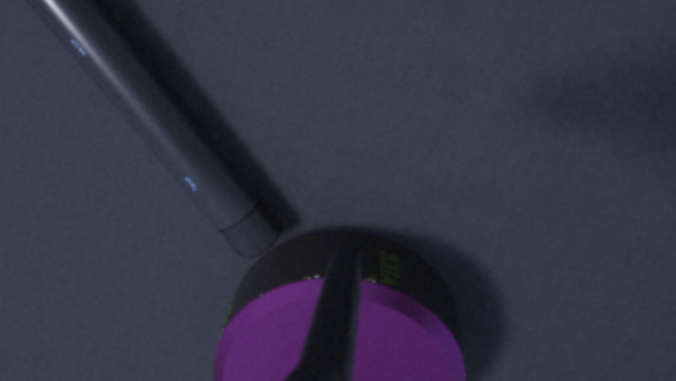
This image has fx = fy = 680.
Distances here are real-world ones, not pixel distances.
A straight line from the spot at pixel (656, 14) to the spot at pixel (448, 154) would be 77 millimetres long.
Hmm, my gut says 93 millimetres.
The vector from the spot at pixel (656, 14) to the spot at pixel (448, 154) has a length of 77 millimetres.
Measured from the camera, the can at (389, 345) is 218 millimetres away.
